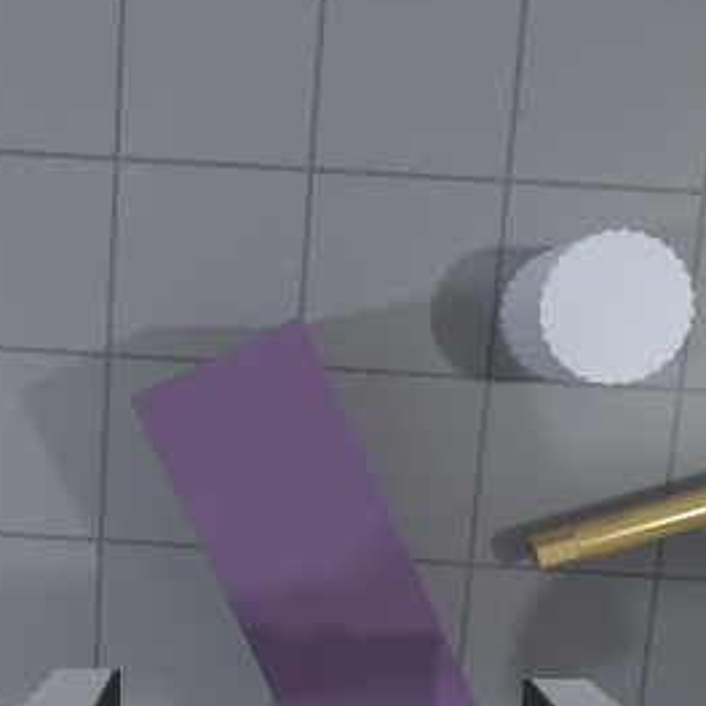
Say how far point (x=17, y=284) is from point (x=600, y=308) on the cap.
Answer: My estimate is 133 millimetres.
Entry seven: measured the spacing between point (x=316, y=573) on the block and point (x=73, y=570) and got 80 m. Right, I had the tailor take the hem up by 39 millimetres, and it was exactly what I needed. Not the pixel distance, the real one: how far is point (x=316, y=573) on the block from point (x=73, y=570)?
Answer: That 80 m doesn't fit this picture. I'd estimate 80 millimetres.
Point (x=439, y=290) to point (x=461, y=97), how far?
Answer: I'd say 44 millimetres.
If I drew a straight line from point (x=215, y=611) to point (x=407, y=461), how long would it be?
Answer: ~61 millimetres
